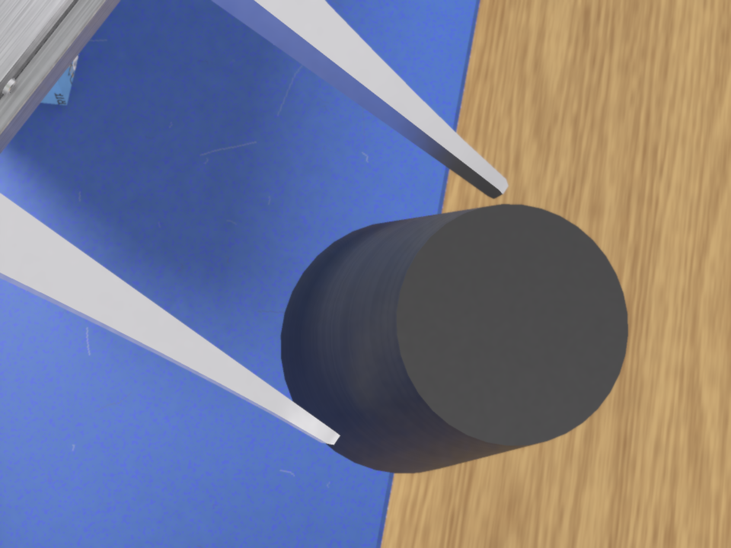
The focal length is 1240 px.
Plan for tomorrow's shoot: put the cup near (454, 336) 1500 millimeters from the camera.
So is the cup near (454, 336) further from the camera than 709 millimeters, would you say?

No

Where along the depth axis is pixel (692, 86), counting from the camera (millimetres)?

1767 millimeters

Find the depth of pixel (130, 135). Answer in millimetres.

625 millimeters

